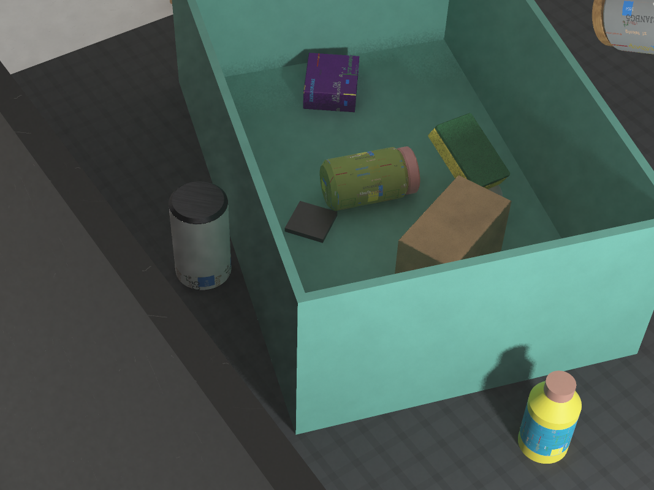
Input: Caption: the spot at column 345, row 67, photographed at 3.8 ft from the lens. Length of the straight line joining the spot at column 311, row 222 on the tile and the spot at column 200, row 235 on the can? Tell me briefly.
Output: Straight line: 0.4 ft.
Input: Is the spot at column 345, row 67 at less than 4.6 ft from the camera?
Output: yes
